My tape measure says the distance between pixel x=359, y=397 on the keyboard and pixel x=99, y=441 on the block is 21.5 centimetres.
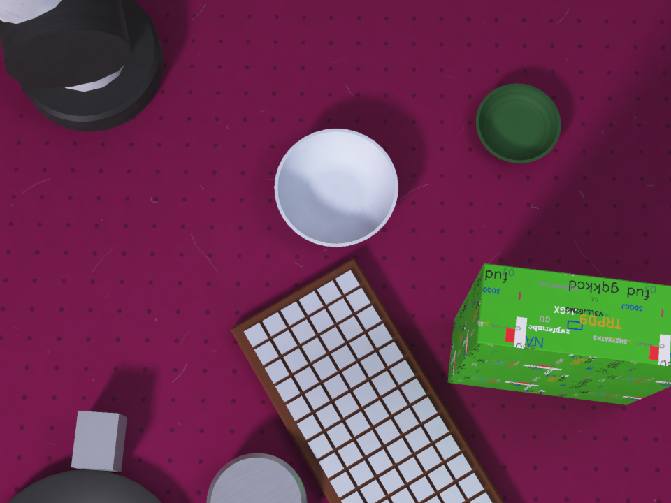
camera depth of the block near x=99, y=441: 88.1 centimetres
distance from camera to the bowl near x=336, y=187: 96.3 centimetres
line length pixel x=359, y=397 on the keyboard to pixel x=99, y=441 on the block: 21.5 centimetres
